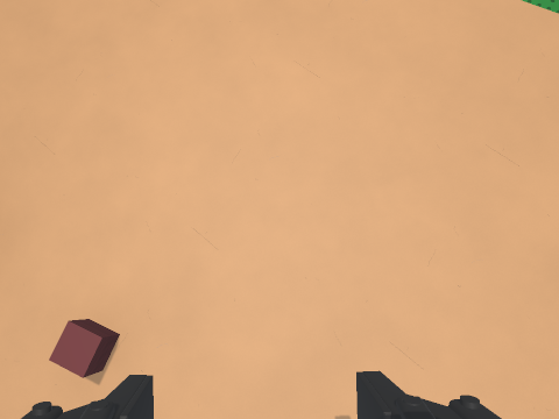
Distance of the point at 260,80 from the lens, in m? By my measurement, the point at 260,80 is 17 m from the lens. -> Roughly 0.296 m. The 17 m figure must have the wrong number or unit.
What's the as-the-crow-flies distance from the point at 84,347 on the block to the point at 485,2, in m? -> Roughly 0.384 m.
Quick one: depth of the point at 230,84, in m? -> Roughly 0.296 m.
